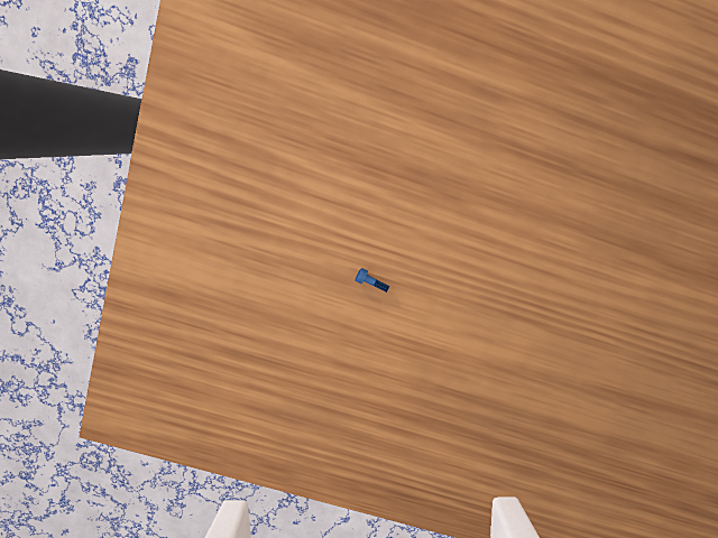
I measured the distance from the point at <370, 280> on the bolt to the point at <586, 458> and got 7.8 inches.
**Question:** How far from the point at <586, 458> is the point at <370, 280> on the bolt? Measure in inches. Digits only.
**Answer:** 7.8

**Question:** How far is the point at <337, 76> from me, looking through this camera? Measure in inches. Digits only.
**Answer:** 9.4

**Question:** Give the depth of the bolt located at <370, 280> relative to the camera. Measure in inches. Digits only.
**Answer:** 10.3

